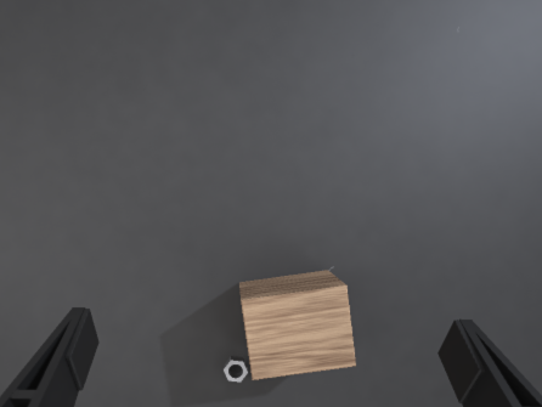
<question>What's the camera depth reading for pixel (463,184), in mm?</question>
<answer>Seen from the camera, pixel (463,184) lies at a depth of 260 mm.</answer>
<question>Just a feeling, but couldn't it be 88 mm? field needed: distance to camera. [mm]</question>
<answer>In camera coordinates, pixel (463,184) has a depth of 260 mm.</answer>
